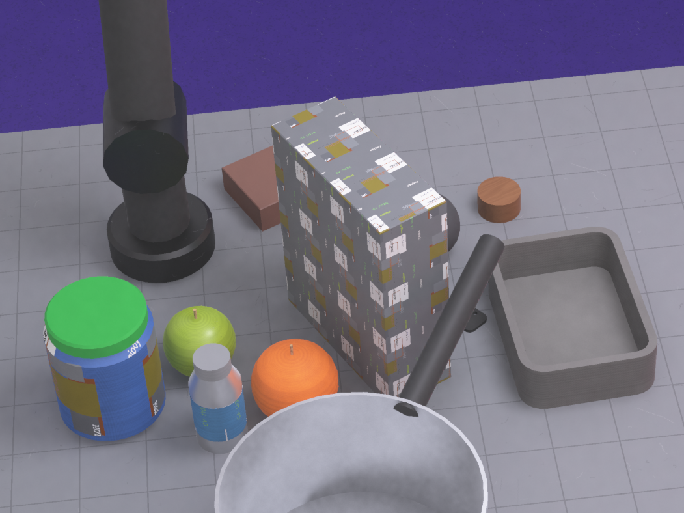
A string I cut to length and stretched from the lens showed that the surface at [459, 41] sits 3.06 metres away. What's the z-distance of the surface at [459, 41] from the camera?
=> 3.06 metres
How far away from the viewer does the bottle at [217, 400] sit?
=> 1.4 metres
